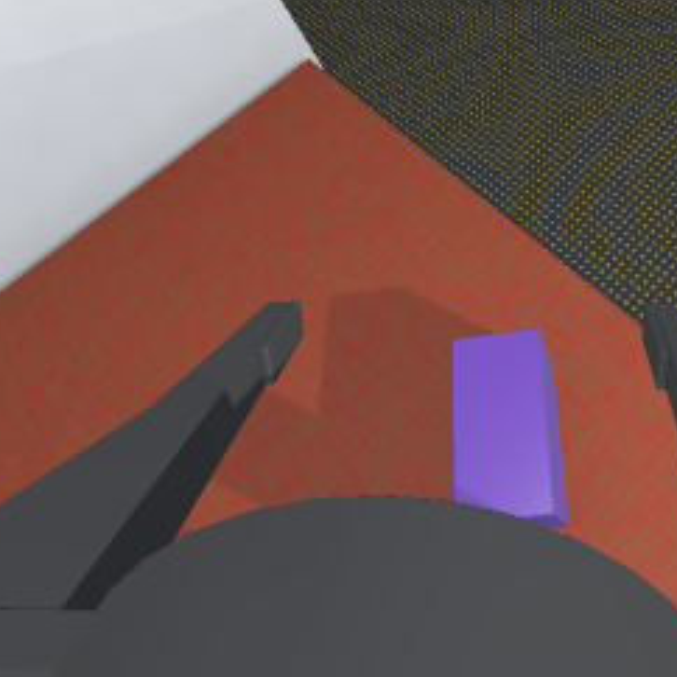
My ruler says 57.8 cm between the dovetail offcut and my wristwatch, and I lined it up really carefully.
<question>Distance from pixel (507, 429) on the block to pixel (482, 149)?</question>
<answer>115.7 cm</answer>
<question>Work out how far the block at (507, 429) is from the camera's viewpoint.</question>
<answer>34.5 cm</answer>
